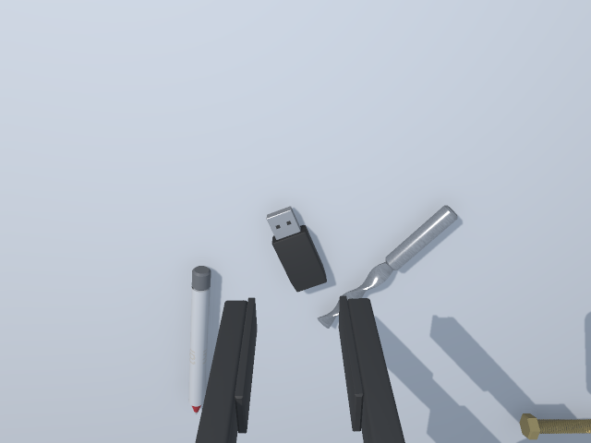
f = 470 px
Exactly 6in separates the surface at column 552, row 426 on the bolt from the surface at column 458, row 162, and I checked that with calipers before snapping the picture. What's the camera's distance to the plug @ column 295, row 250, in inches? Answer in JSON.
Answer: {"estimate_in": 7.3}
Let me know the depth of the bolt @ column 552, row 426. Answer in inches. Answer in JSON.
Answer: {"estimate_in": 9.2}
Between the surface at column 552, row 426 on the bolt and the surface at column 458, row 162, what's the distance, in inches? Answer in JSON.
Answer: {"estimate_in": 6}
